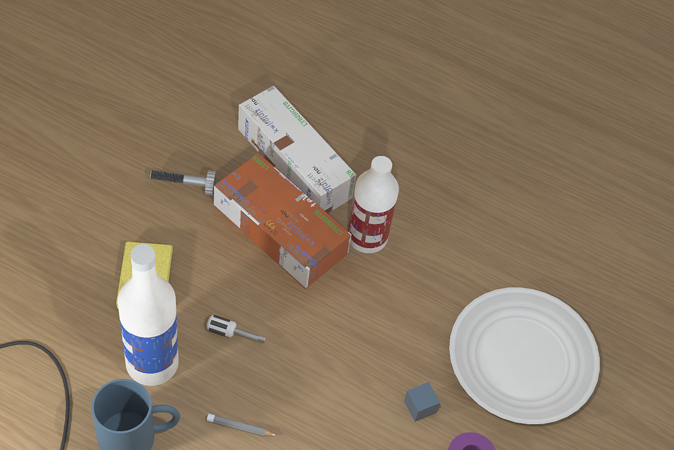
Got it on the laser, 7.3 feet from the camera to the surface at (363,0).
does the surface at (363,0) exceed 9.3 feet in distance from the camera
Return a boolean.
false

